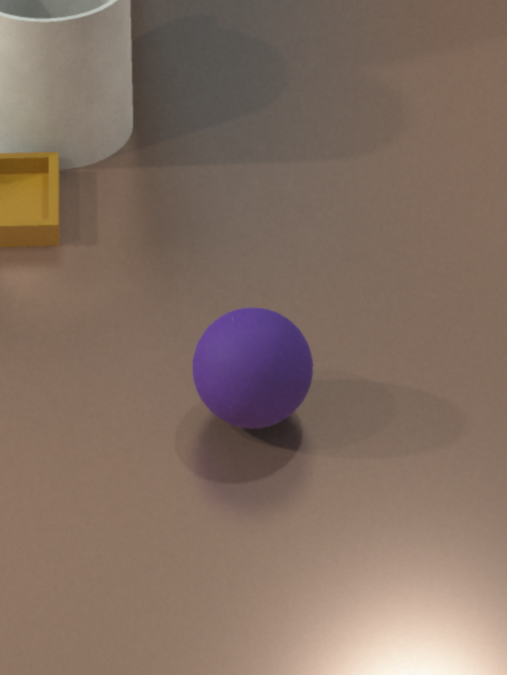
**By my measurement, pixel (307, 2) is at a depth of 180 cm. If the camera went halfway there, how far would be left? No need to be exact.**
90 cm

